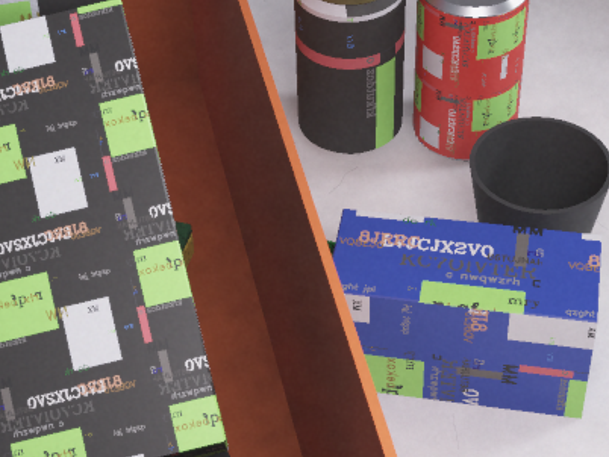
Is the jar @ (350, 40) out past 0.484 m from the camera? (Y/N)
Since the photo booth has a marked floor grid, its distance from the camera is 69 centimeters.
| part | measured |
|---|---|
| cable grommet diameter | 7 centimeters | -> Y
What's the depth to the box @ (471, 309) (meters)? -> 0.598 m
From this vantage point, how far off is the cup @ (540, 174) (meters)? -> 0.691 m
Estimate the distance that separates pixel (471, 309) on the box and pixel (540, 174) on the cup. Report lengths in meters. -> 0.115 m
